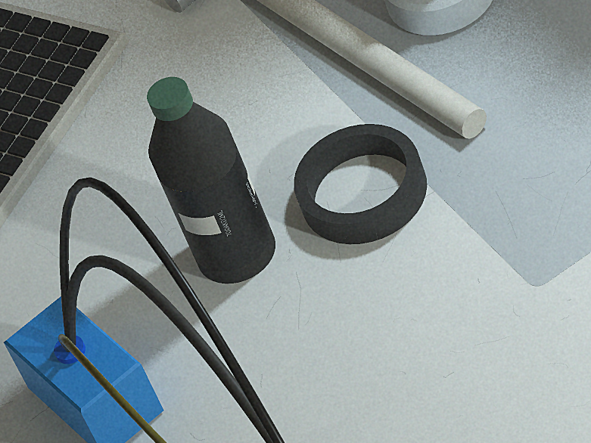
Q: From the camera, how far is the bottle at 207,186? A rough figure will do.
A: 226 cm, roughly.
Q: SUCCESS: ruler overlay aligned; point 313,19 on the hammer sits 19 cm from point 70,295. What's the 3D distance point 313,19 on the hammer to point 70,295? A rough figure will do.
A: I get 19 cm.
